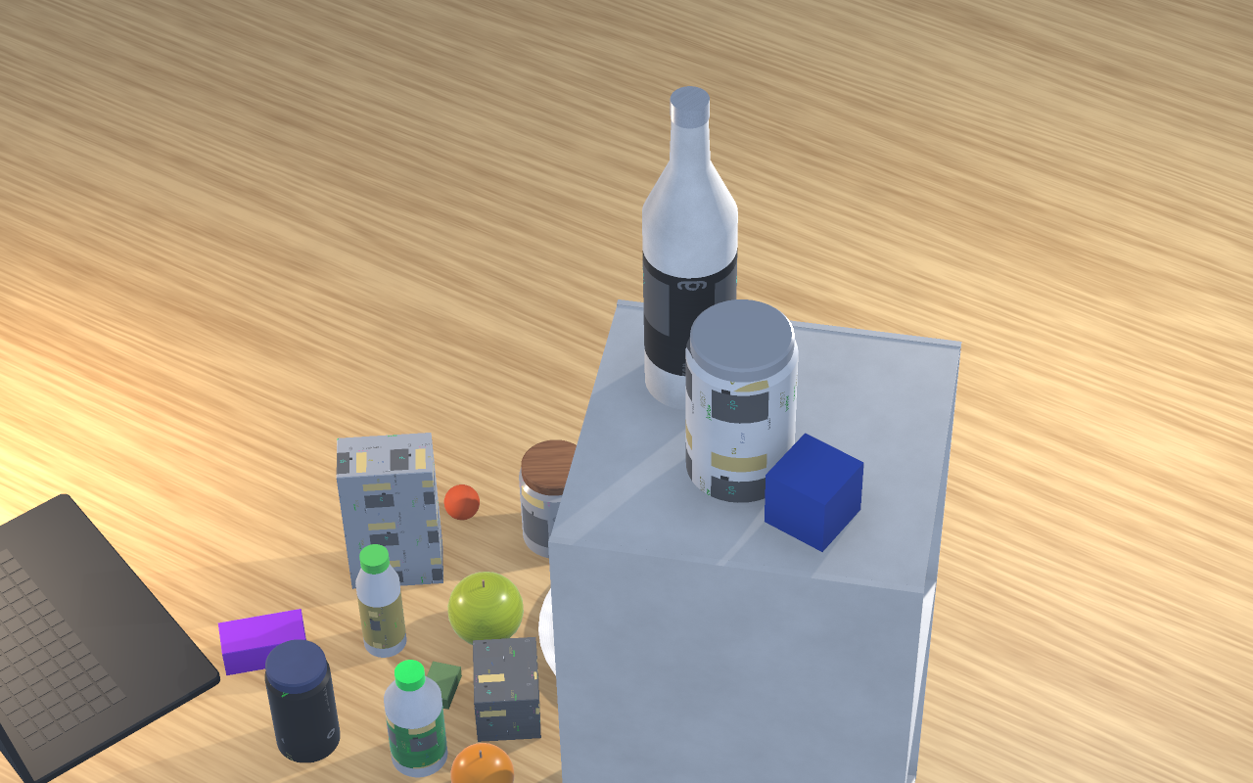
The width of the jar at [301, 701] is 0.2 feet.
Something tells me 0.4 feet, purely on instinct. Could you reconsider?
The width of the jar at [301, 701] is 0.2 feet.
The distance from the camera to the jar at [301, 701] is 8.5 feet.
